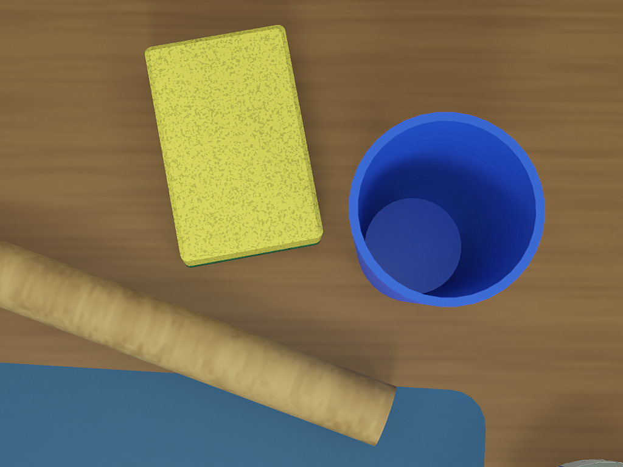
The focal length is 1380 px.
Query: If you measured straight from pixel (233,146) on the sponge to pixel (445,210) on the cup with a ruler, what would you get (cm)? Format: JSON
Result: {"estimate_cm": 9.2}
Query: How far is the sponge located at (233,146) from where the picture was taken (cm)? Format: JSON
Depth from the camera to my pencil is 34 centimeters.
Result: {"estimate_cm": 54.2}
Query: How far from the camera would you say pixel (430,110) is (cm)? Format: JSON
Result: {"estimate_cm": 57.4}
